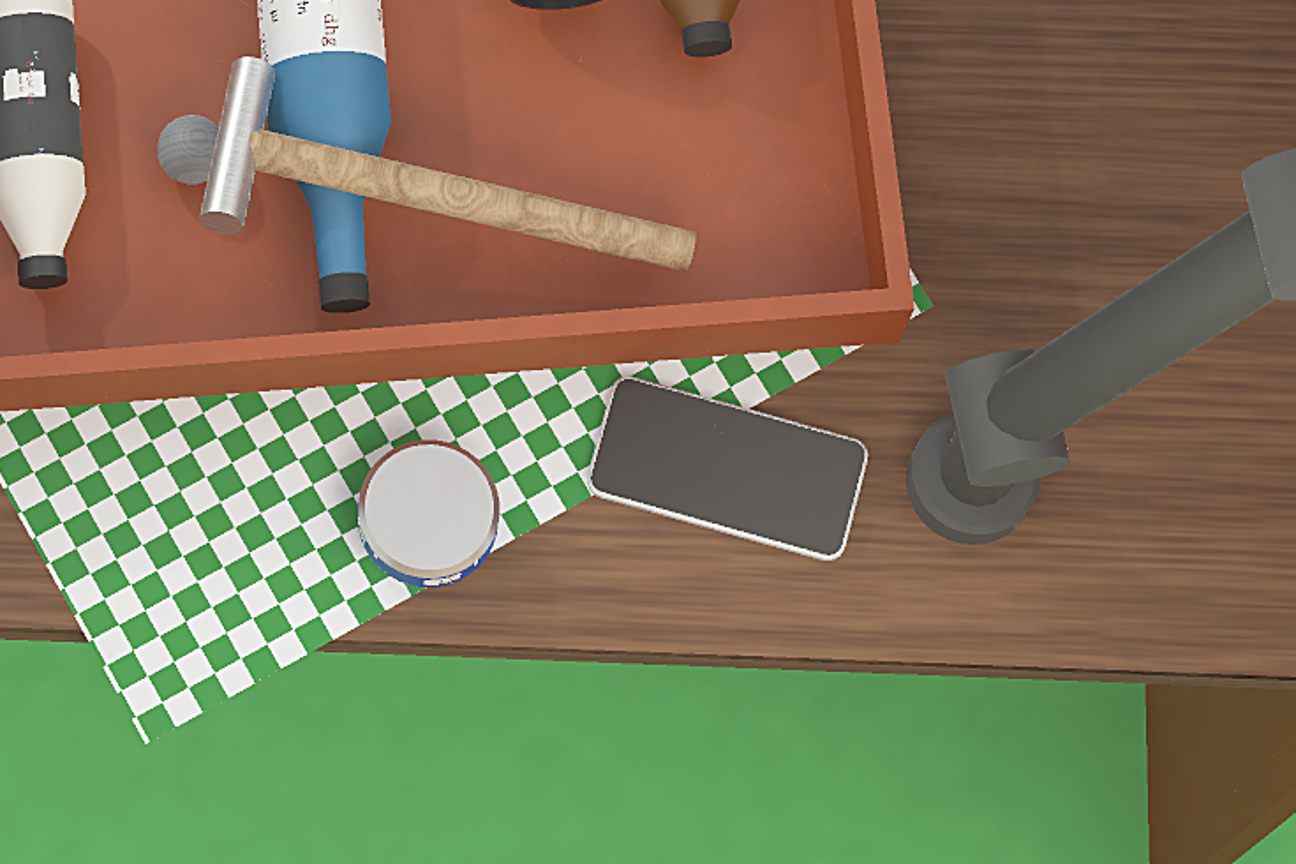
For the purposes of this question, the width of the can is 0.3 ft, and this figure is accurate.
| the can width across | 0.3 ft |
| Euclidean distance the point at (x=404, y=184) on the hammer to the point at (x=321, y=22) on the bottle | 0.4 ft |
